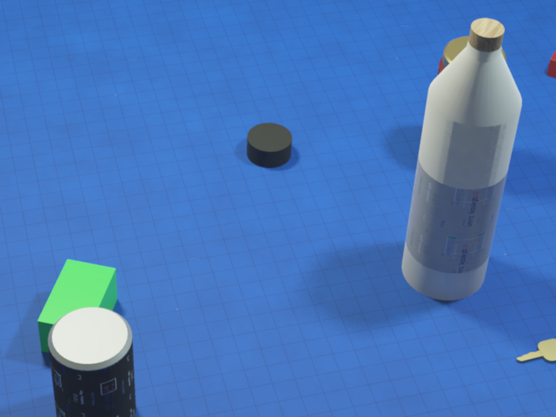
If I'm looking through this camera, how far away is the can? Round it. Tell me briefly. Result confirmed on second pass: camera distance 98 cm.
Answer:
98 cm from the camera.
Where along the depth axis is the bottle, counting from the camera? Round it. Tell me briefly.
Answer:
It's 107 cm away.
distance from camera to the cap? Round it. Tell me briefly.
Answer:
129 cm.
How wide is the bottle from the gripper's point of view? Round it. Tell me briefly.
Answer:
7 cm wide.
